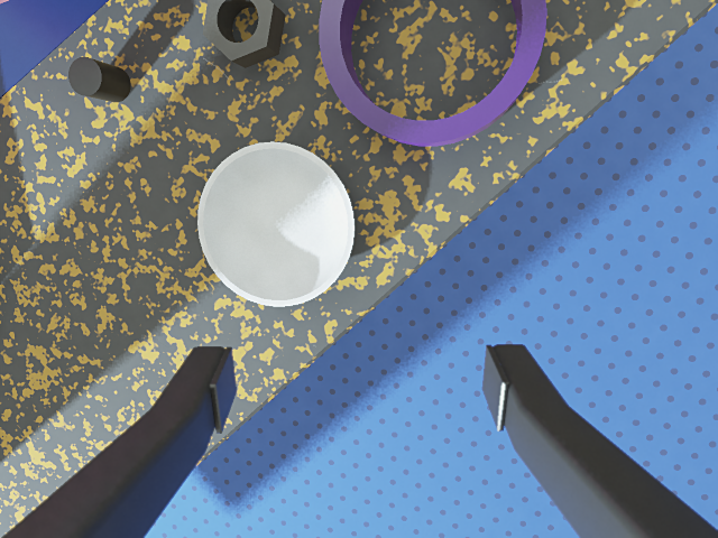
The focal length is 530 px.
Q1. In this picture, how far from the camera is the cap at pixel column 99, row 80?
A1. 26 centimeters

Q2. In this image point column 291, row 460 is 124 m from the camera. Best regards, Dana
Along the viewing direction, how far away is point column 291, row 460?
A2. That 124 m doesn't fit this picture. I'd estimate 124 centimeters.

